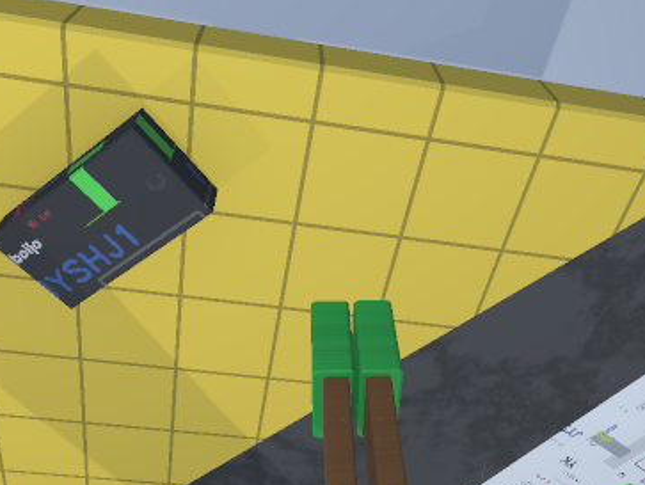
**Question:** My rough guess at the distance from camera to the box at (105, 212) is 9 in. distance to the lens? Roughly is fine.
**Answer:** 10 in

